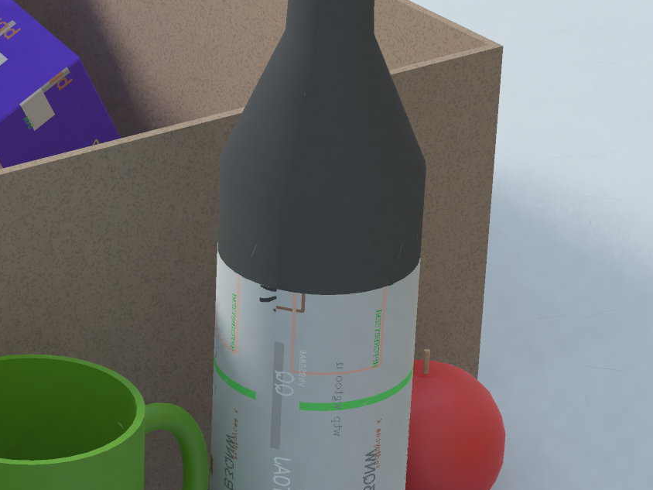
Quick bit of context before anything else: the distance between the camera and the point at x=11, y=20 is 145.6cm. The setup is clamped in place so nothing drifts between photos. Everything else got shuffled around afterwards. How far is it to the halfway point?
72.8cm
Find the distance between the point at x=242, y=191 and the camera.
112.7cm
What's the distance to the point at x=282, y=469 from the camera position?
116.6cm
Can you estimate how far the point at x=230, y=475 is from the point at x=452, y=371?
14.2cm
